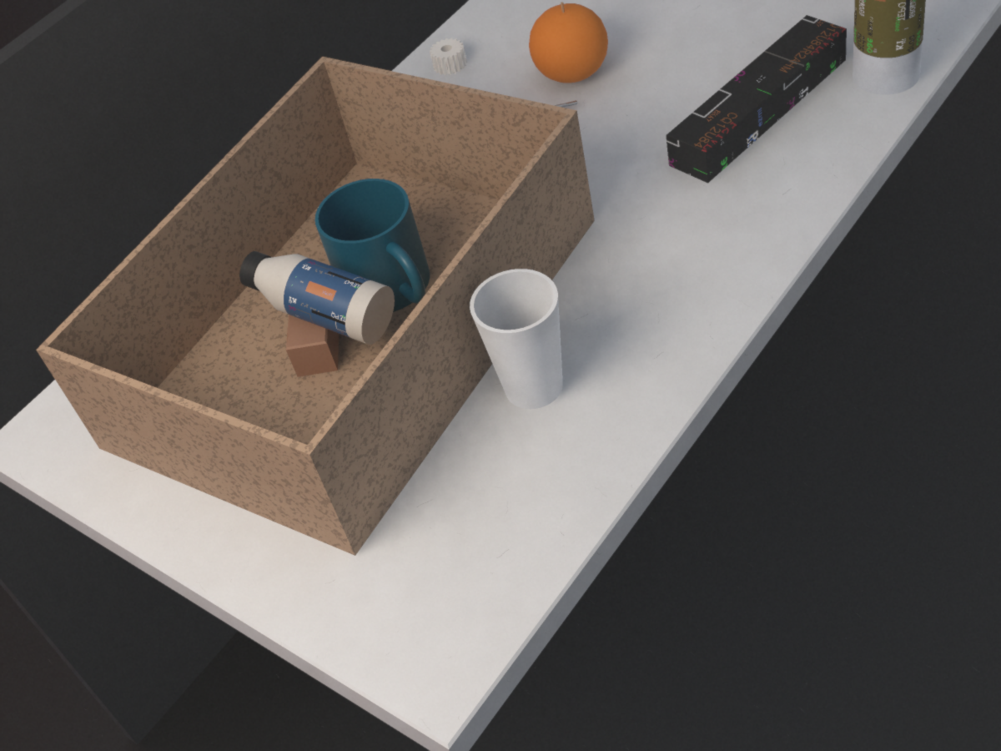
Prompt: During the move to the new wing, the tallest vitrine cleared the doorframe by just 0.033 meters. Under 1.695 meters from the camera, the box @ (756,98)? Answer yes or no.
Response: yes

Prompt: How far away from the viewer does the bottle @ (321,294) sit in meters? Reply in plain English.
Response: The depth is 1.037 meters.

